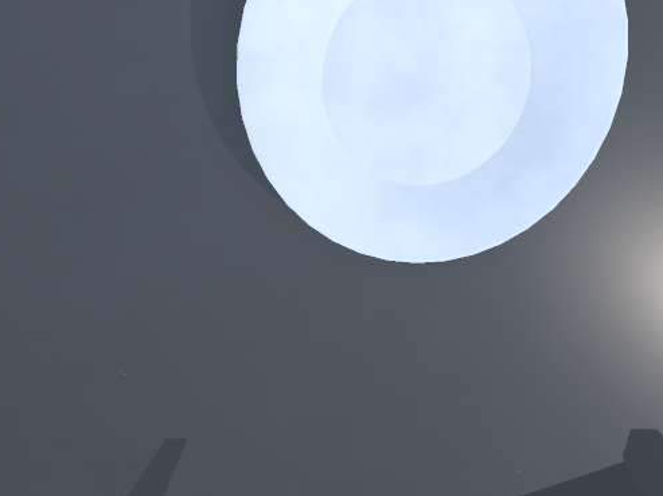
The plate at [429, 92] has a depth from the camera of 30.3 cm.
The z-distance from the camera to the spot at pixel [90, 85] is 31 cm.
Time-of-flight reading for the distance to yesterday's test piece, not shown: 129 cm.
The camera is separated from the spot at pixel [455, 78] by 30 cm.
